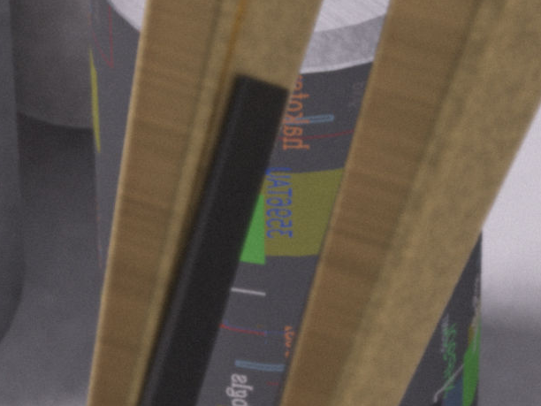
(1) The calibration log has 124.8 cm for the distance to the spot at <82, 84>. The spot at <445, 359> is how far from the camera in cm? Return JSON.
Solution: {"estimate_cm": 116.7}
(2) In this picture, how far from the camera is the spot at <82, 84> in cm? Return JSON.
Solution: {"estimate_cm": 124.8}
